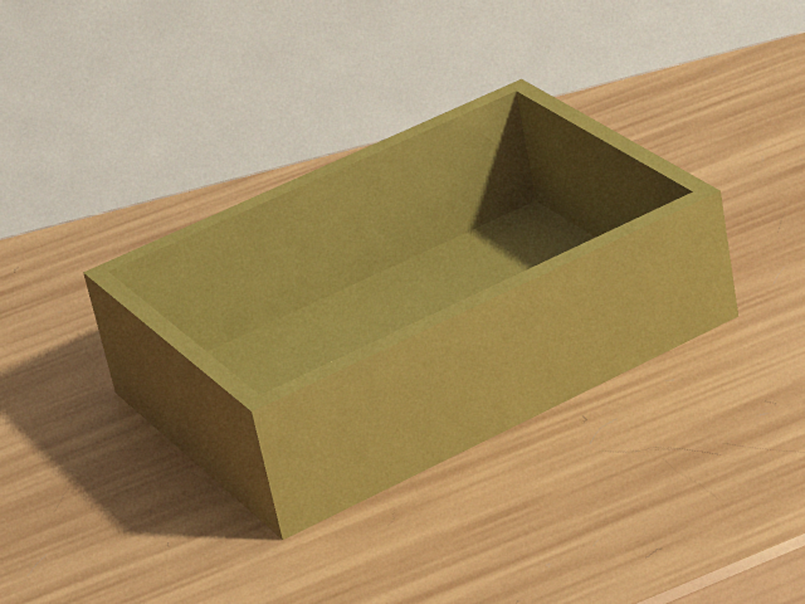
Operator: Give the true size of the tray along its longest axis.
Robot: 0.172 metres
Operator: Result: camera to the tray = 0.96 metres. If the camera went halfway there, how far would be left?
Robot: 0.48 metres
